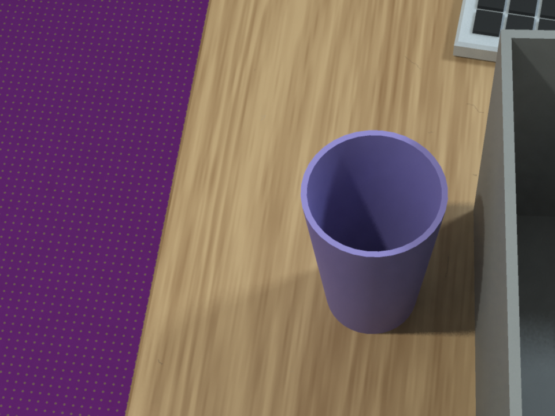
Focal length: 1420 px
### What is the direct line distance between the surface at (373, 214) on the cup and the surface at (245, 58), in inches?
About 6.3 in, straight-line.

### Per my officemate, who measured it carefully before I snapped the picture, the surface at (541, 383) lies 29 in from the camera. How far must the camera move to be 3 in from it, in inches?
Going by the figure you gave, it's 26 in.

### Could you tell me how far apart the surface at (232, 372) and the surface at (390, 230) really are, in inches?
Straight line: 4.5 in.

